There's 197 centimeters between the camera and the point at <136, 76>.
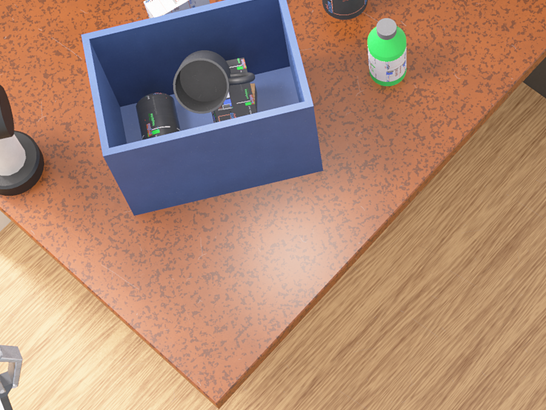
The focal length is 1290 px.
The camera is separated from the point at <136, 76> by 197 centimeters.
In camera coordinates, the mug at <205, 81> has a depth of 190 centimeters.
